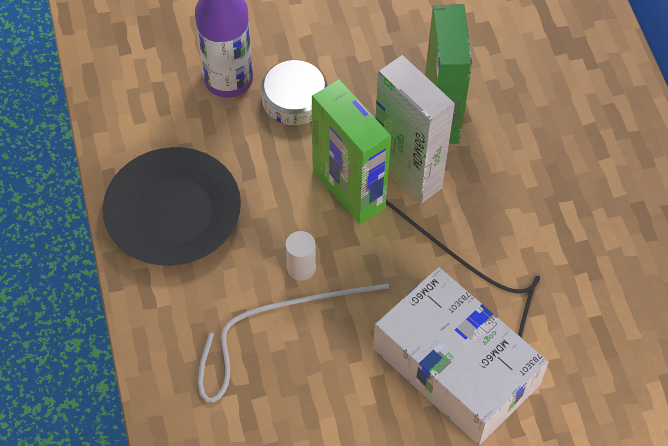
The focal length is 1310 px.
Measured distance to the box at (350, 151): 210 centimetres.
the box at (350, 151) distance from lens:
210 centimetres
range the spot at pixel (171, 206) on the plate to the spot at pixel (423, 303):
49 centimetres
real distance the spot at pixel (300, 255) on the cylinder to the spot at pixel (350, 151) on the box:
19 centimetres
